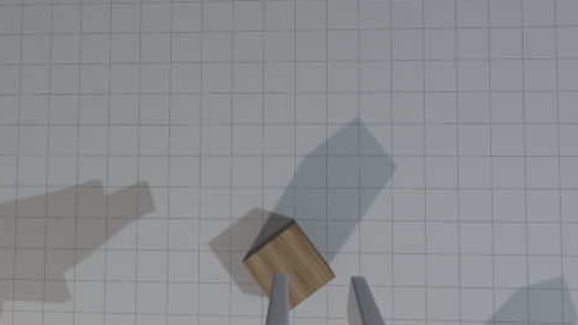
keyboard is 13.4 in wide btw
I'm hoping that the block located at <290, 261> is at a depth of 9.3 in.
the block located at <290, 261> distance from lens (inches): 9.9
